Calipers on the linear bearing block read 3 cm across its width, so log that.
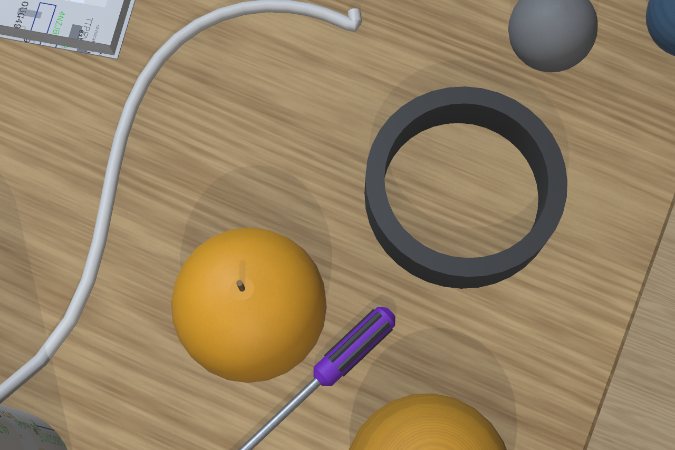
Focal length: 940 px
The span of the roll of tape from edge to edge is 9 cm.
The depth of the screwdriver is 42 cm.
